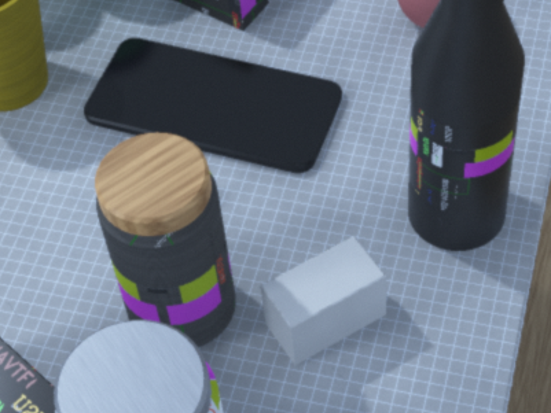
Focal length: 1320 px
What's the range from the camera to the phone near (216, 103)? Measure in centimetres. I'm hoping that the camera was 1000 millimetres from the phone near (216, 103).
86 centimeters
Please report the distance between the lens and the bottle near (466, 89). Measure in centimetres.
67.5 centimeters
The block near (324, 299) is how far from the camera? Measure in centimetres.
72.4 centimeters
